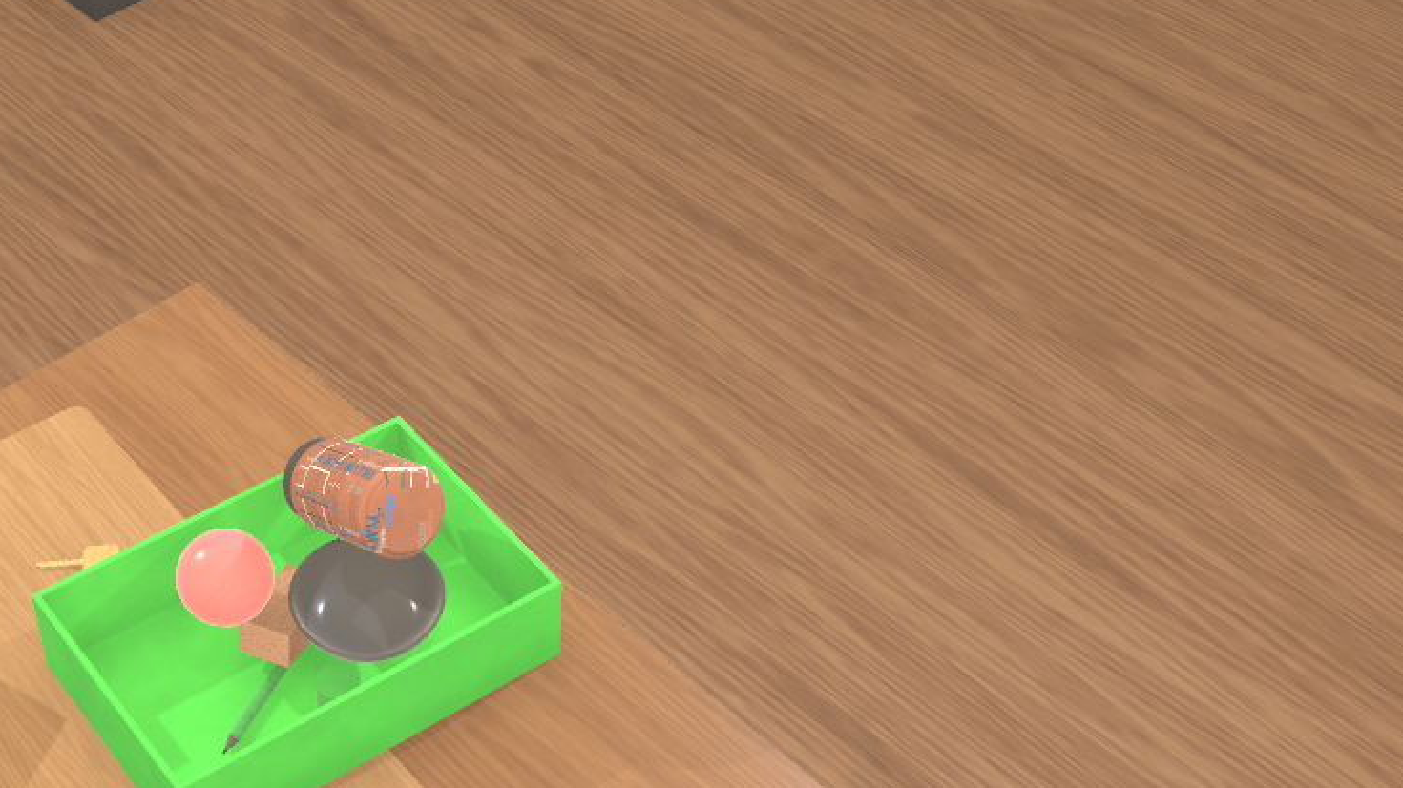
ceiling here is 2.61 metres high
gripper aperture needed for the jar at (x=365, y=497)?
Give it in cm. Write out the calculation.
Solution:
Distance ≈ 150.3 cm
Opposite edges: (348, 540), (378, 450)
Span in pixels = √((378 − 348)² + (540 − 450)²) = 95 px
Focal length ≈ 2250 px
Real span = distance × span in pixels / focal length = 150.3 × 95 / 2250 = 6.3 cm
